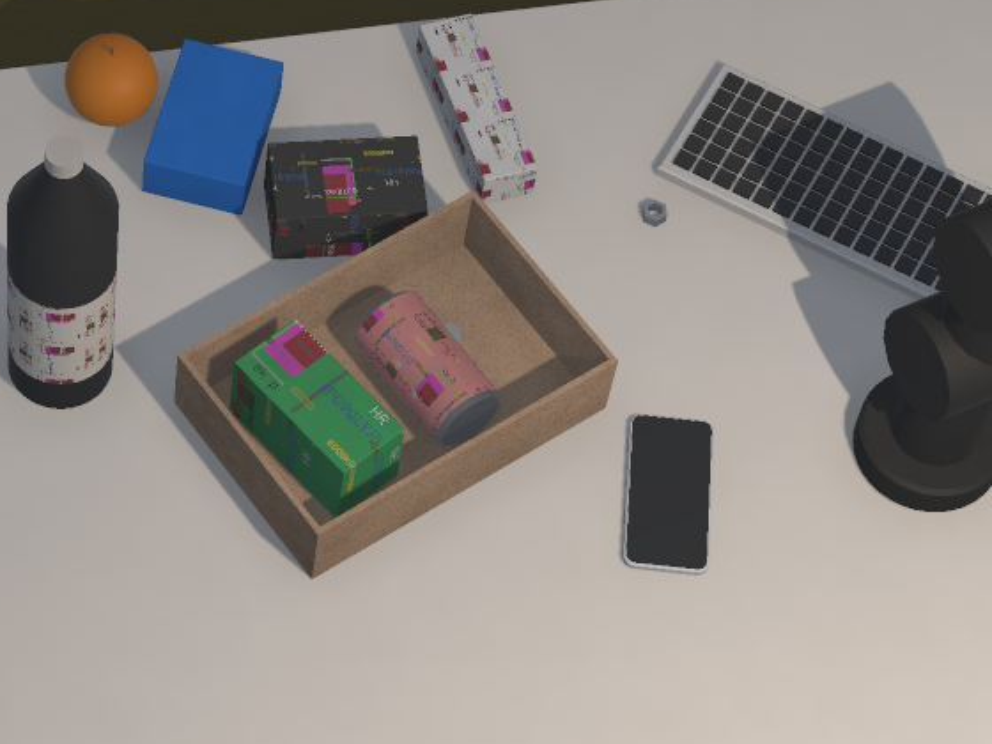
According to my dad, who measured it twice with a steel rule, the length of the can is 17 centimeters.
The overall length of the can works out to 17 centimeters.
